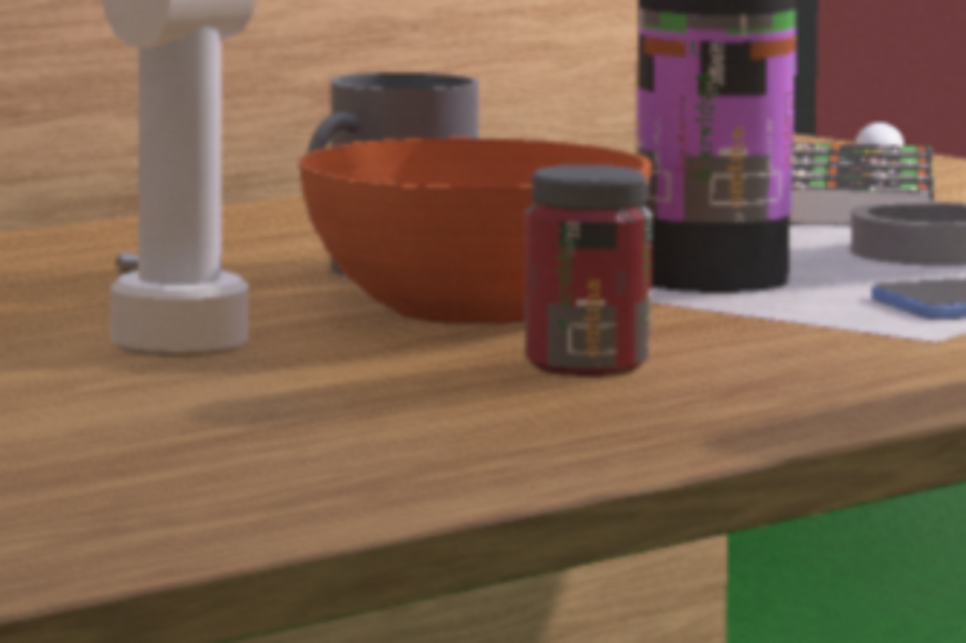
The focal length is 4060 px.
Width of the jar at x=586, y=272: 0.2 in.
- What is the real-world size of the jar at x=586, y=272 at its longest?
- 0.3 feet
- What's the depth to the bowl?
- 6.9 feet
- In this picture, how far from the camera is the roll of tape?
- 7.7 feet
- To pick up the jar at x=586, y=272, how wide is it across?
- I think there's been a mix-up: it looks like 0.2 feet, not 0.2 in.
